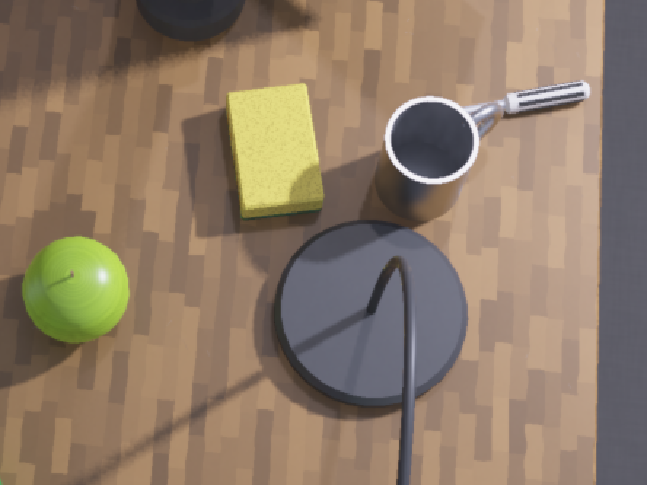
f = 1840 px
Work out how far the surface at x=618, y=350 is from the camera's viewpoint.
7.6 feet.
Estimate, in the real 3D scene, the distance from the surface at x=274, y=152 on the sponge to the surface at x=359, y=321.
0.5 feet.
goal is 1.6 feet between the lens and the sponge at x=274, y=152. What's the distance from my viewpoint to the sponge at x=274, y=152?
4.6 feet.
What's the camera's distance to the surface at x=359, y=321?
4.5 feet.
